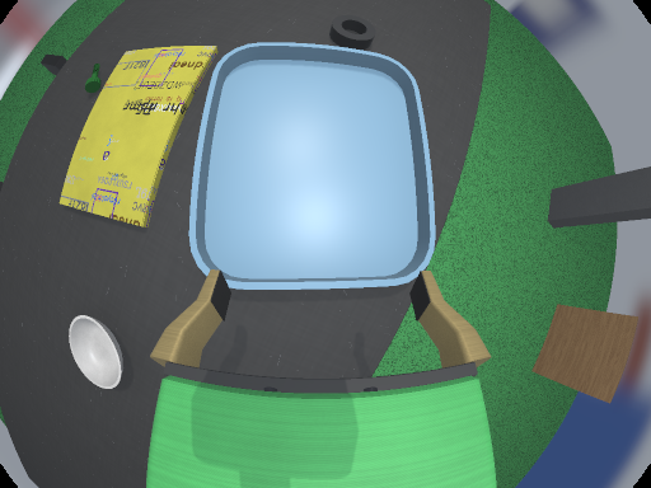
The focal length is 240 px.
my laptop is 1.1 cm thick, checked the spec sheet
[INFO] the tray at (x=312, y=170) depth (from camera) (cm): 21.6
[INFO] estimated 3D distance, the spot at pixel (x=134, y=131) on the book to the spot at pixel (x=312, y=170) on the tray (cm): 19.7
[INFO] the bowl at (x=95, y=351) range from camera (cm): 17
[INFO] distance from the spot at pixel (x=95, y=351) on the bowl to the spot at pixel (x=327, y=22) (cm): 49.5
